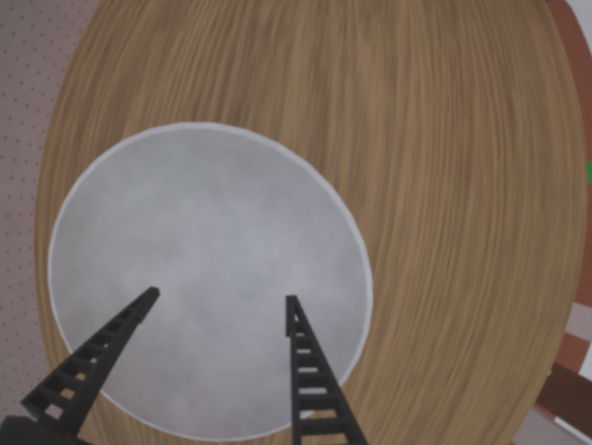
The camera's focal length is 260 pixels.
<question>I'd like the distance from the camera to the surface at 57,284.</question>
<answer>9.5 cm</answer>
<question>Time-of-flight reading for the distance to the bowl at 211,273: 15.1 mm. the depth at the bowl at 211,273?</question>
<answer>About 15.1 cm, going by the photo. Is 15.1 mm a typo?</answer>
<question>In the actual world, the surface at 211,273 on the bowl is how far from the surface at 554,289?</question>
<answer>40.2 cm</answer>
